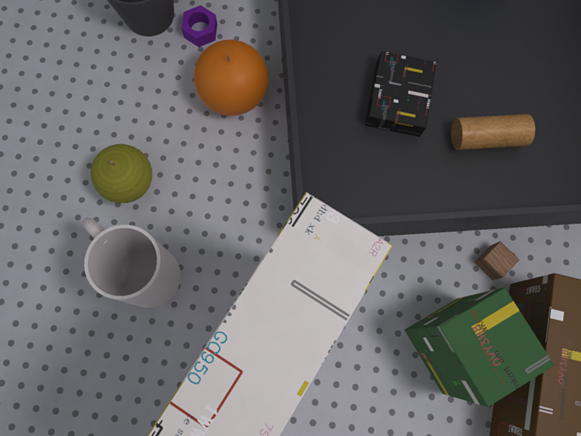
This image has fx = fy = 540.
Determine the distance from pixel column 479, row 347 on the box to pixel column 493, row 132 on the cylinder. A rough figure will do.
0.26 meters
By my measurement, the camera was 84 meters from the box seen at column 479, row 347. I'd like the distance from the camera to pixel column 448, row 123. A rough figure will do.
0.64 meters
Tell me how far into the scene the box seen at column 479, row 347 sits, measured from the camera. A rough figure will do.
About 0.46 meters, going by the photo. Is 84 meters a typo?
